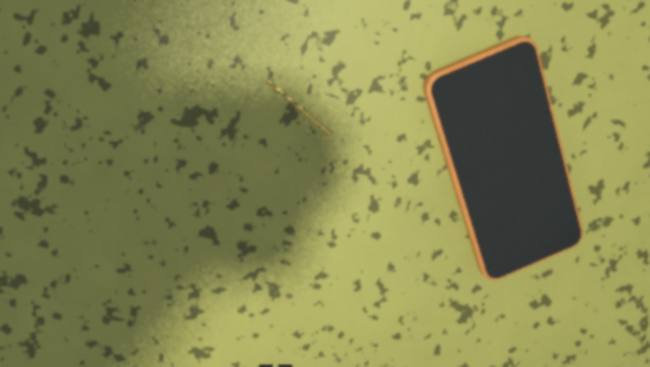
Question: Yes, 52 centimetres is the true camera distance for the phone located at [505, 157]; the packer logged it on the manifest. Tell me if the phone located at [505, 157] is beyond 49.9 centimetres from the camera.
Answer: Yes.

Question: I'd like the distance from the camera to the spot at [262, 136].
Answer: ~48.4 centimetres.

